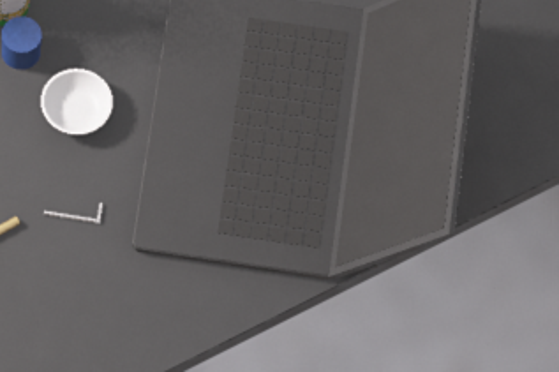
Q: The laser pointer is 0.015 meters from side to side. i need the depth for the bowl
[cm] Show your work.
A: True size ≈ 7.8 cm
Edges: (41, 101), (111, 101)
Size in the image = 111 − 41 = 70 px
Focal length ≈ 4220 px
Distance from the camera = focal length × true size / size in the image = 4220 × 7.8 / 70 = 470.2 cm
